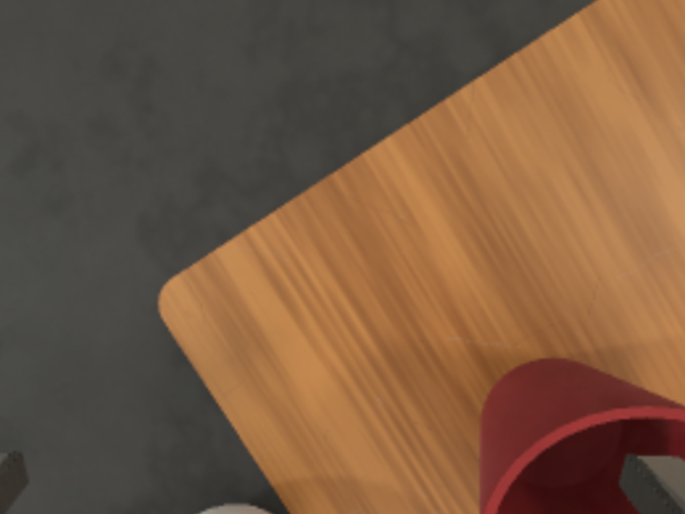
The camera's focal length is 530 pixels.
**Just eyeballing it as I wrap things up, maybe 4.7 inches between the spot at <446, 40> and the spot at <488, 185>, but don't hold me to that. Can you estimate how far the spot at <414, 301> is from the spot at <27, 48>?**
About 8 inches apart.

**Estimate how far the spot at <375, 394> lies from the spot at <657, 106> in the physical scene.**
Close to 6.4 inches.

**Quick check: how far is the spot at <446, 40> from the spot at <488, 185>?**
The distance is about 2.4 inches.

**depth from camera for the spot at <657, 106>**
Around 8.4 inches.

